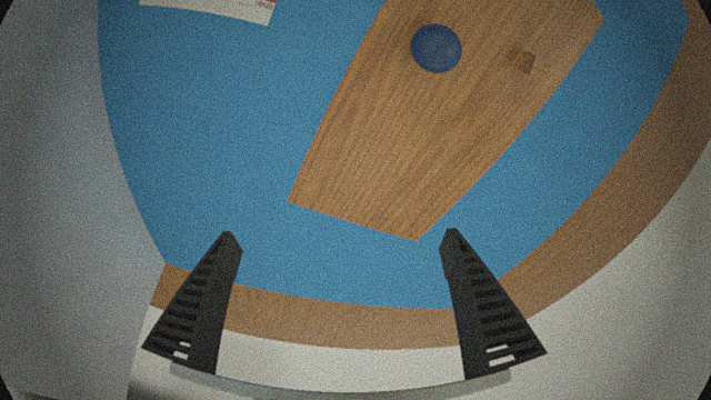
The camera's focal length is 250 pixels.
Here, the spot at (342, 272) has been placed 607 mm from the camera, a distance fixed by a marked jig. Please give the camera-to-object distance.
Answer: 607 mm
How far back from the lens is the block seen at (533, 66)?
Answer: approximately 222 mm
